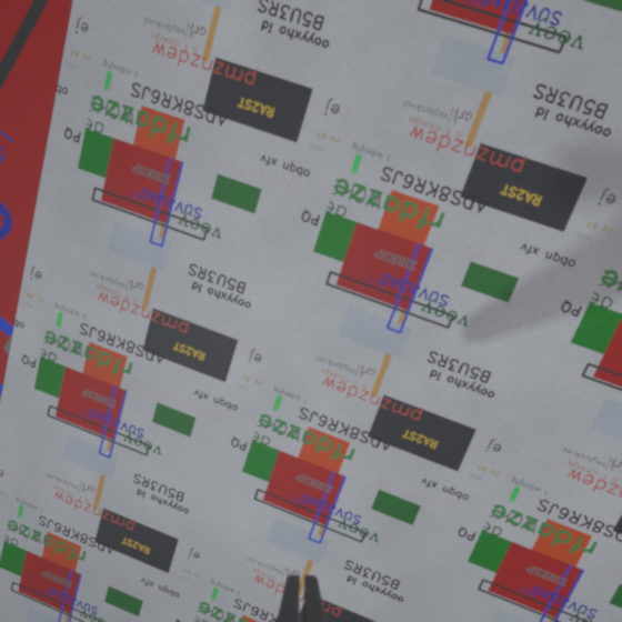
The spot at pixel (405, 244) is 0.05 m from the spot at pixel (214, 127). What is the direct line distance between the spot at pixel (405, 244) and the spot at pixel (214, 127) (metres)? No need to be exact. 0.05 m
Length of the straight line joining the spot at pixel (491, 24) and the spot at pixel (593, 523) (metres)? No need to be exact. 0.11 m
